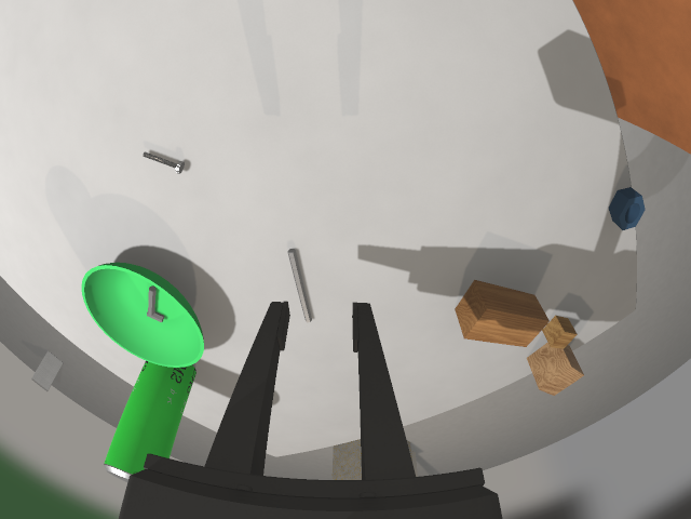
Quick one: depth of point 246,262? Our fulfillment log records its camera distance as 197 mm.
197 mm.

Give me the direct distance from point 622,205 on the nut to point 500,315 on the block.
118 mm.

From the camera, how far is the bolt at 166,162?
150 mm.

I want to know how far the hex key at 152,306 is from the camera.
214 mm.

